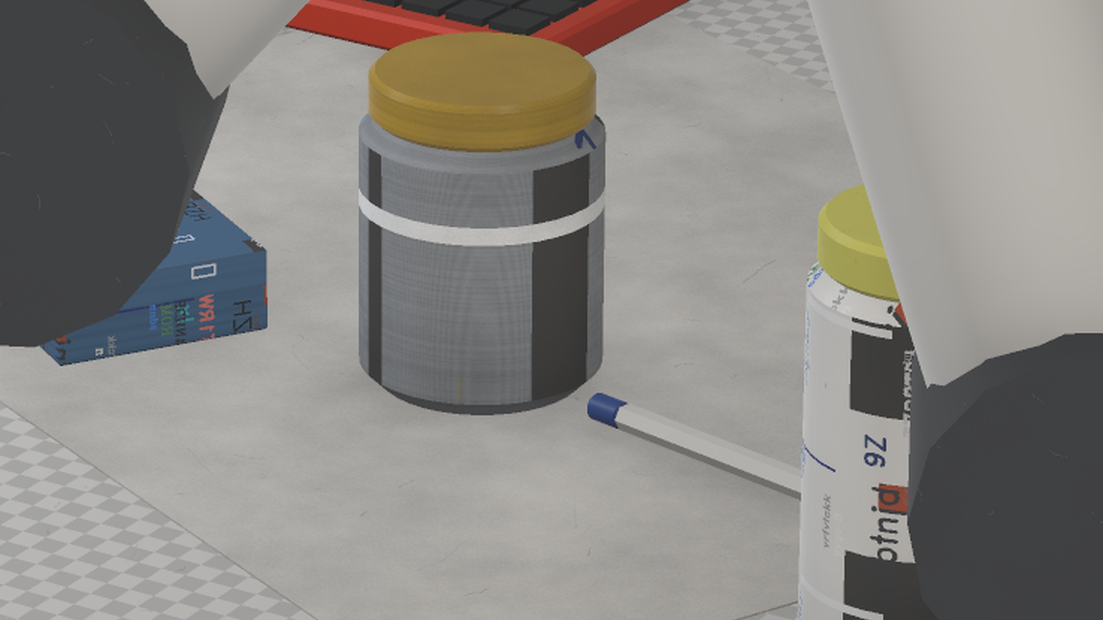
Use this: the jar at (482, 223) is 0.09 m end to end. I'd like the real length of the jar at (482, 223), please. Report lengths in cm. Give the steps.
Real span ≈ 9.0 cm (given)
No estimate is needed, so the answer is 9.0 cm.
